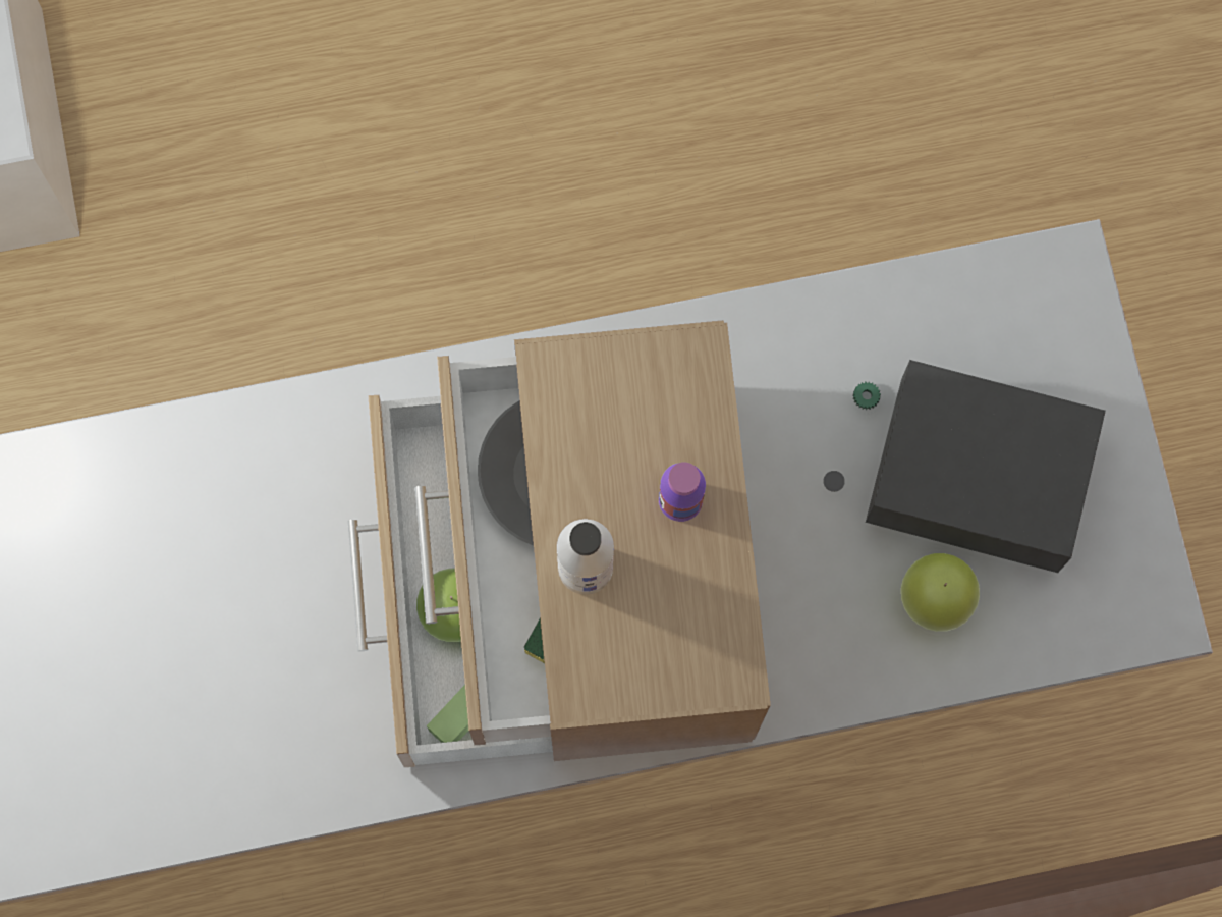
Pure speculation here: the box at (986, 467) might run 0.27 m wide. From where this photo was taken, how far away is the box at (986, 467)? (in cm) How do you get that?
Physical size ≈ 21.9 cm
Opposite edges: (886, 440), (1086, 492)
Size in pixels = √((1086 - 886)² + (492 - 440)²) = 207 px
Focal length ≈ 2650 px
Distance = focal length × physical size / size in pixels = 2650 × 21.9 / 207 = 280.4 cm
